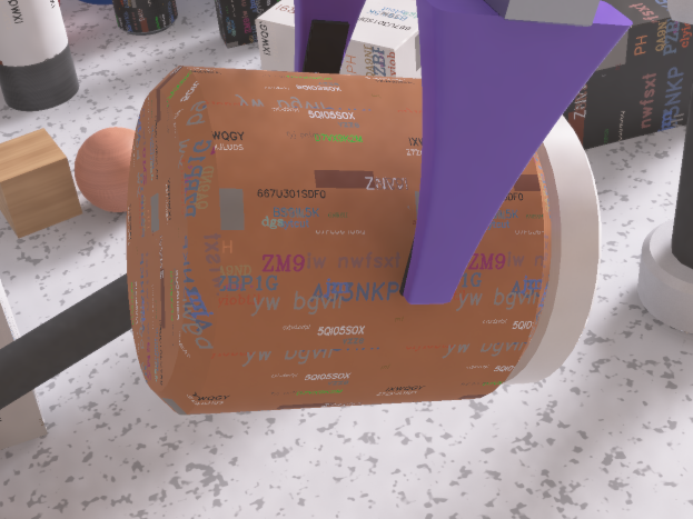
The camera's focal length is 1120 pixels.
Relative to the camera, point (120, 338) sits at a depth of 25.7 in.
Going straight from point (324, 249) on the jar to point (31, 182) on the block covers 20.2 in.
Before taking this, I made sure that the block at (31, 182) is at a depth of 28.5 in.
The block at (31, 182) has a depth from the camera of 28.5 in.
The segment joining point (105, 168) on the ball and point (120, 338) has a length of 4.9 in.
